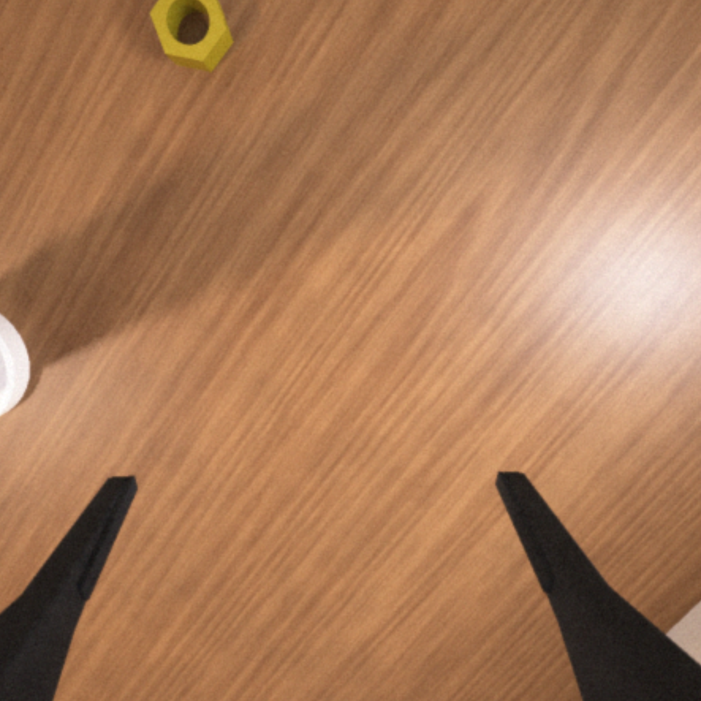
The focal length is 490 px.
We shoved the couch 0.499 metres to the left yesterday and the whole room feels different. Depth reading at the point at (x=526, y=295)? 0.339 metres
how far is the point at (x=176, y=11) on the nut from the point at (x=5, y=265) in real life 0.198 metres
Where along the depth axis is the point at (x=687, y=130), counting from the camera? 0.318 metres
